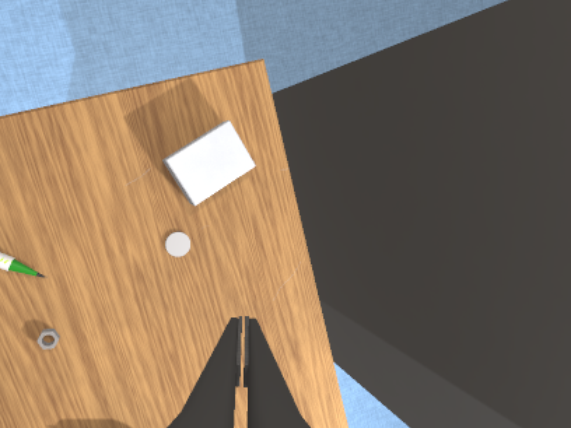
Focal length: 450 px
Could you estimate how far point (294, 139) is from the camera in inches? 42.5 inches
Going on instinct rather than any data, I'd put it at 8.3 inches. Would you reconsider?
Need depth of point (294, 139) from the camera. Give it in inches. 42.5 inches
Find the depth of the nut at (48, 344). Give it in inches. 12.4 inches
